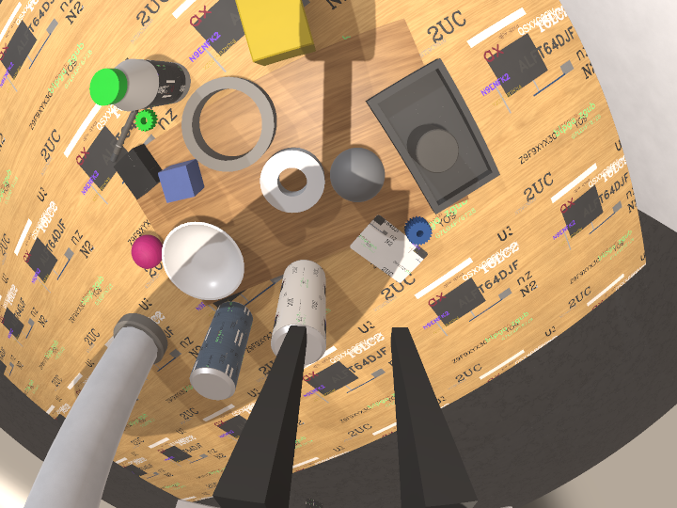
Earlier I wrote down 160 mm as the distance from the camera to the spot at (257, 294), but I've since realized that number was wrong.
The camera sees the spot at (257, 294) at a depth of 452 mm.
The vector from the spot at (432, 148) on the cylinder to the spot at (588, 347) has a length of 2142 mm.
